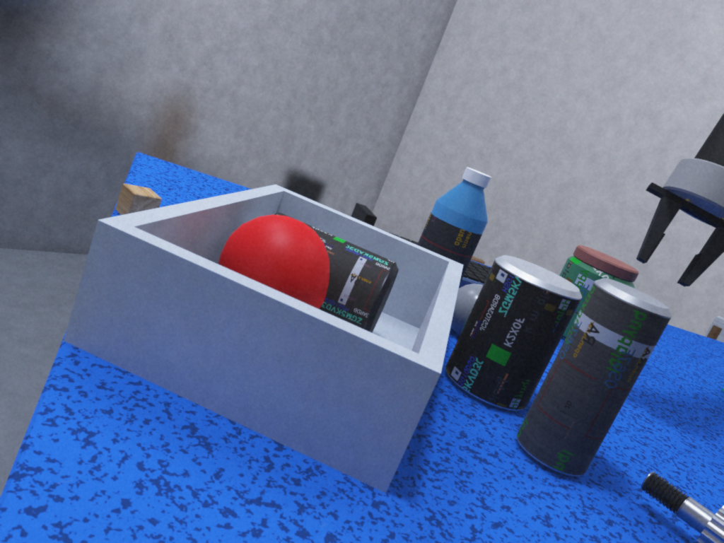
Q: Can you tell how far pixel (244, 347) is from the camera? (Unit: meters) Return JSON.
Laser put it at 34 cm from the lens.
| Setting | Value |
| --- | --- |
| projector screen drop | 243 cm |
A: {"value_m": 0.34}
